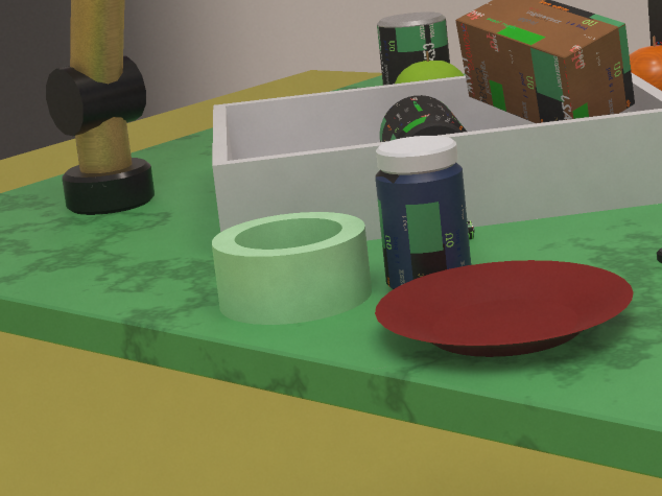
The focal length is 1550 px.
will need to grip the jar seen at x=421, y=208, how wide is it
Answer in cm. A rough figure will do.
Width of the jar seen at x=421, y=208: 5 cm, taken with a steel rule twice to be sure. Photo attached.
5 cm.

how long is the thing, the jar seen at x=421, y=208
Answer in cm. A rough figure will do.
About 8 cm.

